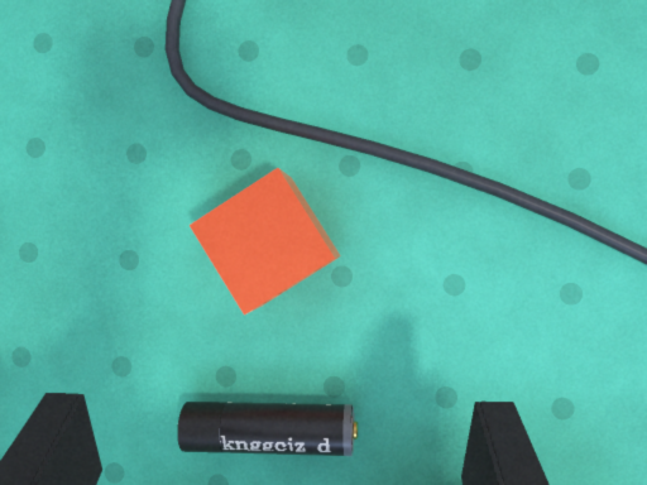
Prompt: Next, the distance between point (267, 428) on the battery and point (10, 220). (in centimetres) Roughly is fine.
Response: 11

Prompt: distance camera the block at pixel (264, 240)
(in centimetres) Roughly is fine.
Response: 16

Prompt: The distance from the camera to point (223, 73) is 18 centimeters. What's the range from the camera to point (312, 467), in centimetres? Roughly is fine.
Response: 18

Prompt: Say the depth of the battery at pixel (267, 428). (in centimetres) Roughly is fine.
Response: 16

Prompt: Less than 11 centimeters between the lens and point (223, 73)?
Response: Nope.

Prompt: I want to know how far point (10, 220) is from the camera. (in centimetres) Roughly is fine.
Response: 19

